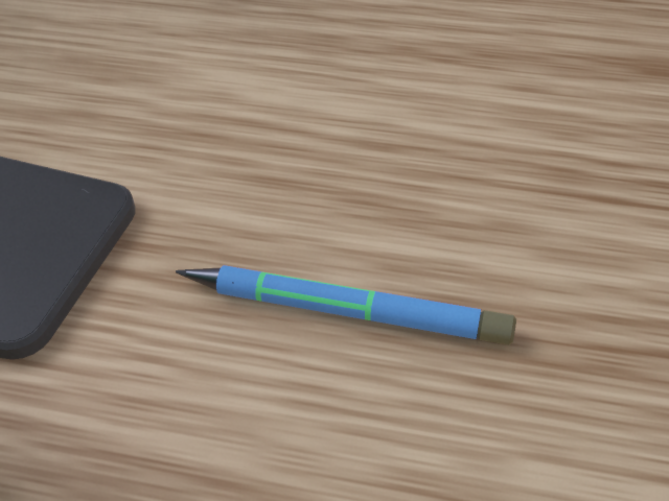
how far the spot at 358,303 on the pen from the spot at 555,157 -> approximately 4.1 inches
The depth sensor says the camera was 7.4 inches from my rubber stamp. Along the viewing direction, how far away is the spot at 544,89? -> approximately 13.8 inches
